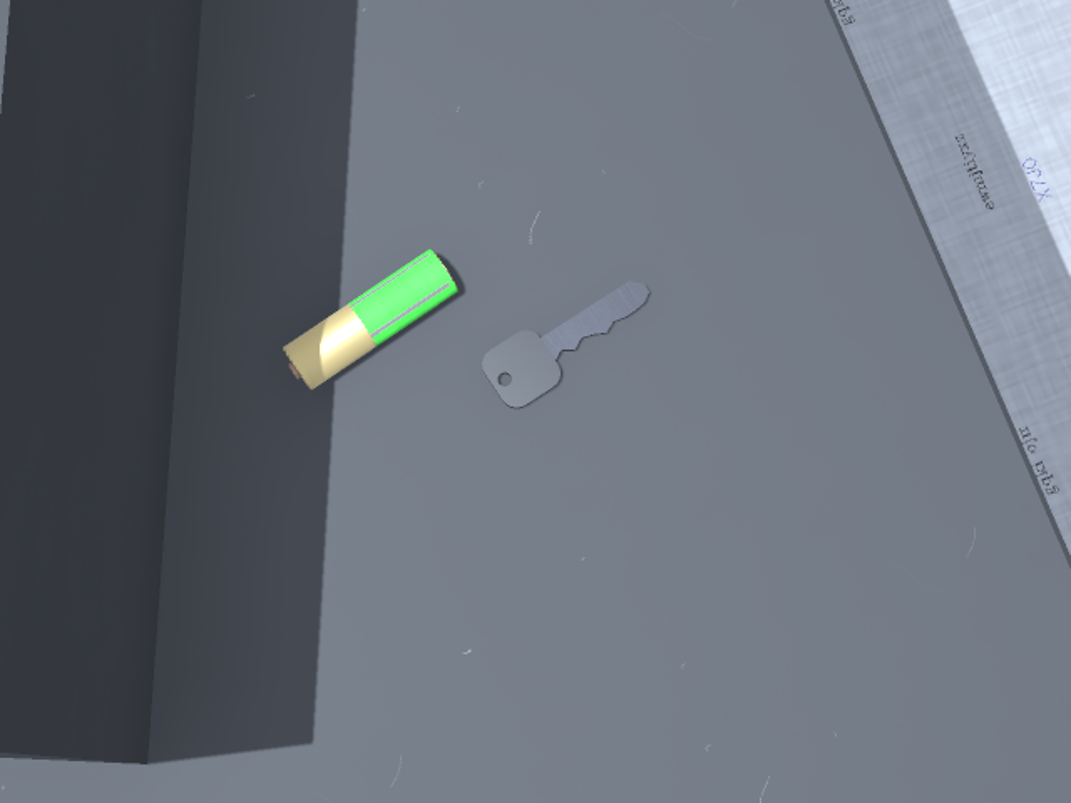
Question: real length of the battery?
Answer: Maybe 5.1 cm.

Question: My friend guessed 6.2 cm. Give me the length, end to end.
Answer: around 5.1 cm

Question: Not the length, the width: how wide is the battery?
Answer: Just about 1.3 cm.

